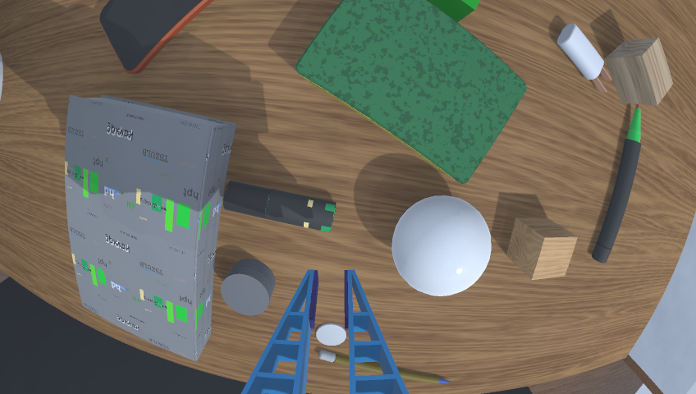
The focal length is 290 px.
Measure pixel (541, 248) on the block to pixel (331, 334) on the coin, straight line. ~161 mm
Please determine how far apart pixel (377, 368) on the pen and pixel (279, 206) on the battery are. ~161 mm
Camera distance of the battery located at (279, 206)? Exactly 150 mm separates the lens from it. 150 mm
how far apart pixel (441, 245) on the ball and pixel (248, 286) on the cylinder ~113 mm
